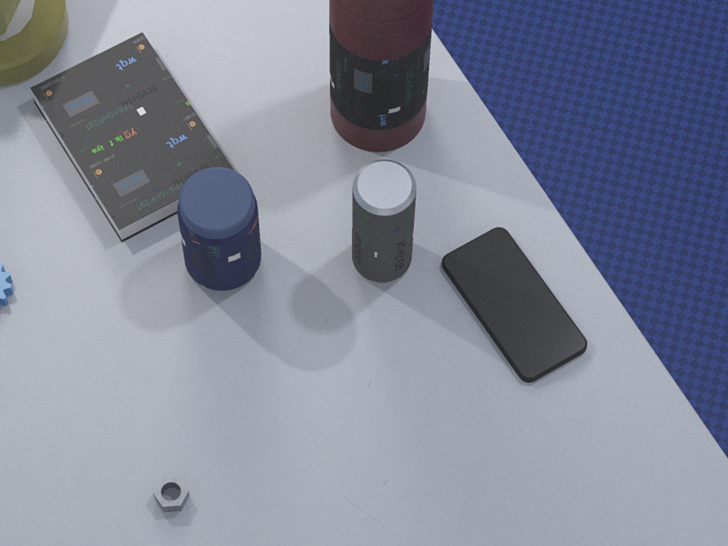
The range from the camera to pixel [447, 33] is 10 ft.
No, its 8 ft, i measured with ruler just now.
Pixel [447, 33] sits 8 ft from the camera.
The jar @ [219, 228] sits 5 ft from the camera.
